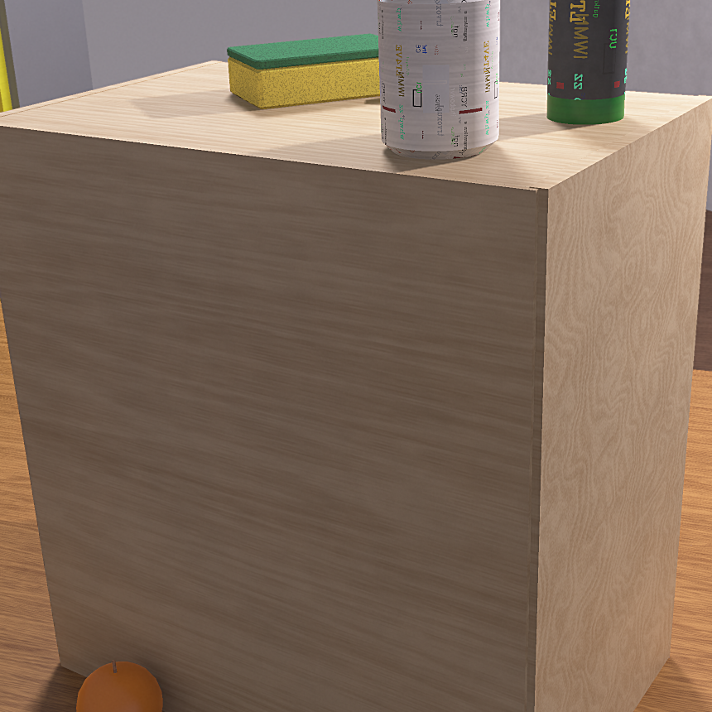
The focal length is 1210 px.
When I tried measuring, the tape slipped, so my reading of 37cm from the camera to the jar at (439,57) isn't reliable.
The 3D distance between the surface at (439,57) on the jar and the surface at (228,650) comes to 44.8cm.
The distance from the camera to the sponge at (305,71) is 81.6cm.
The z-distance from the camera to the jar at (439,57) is 64cm.
